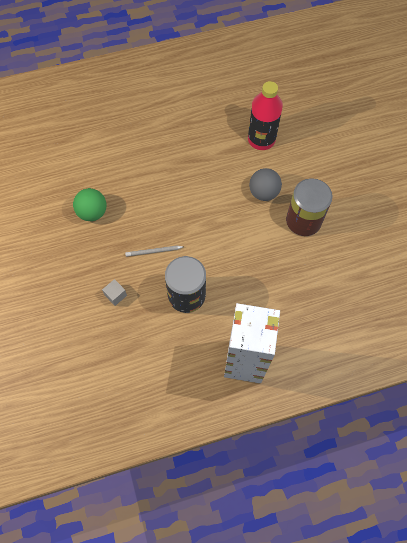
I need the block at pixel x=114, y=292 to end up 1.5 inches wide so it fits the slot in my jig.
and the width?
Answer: approx. 1.3 inches
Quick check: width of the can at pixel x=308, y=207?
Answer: approx. 2.8 inches
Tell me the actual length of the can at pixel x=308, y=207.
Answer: approx. 4.8 inches
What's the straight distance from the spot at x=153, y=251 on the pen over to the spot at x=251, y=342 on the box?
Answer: approx. 14.3 inches
